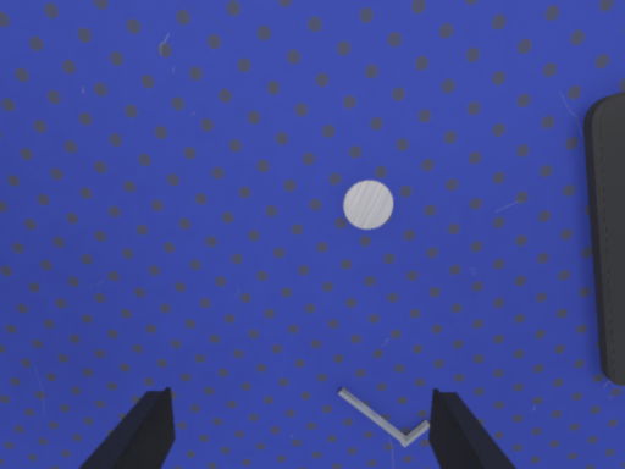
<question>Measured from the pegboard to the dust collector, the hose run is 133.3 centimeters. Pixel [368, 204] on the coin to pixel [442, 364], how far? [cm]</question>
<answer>around 10.4cm</answer>
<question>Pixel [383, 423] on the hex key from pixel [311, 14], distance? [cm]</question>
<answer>around 21.7cm</answer>
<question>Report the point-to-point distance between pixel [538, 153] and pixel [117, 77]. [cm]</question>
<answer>around 19.9cm</answer>
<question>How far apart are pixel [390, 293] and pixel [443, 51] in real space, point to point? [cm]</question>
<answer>around 11.8cm</answer>
